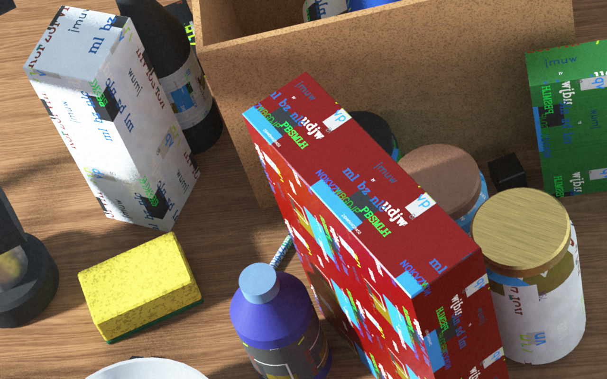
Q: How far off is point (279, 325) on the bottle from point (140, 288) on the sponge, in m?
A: approximately 0.178 metres
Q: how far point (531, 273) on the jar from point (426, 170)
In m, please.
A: approximately 0.137 metres
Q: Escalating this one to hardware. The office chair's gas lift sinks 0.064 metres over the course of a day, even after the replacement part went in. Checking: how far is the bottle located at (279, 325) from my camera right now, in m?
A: approximately 1.158 metres
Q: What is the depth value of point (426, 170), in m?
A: approximately 1.182 metres
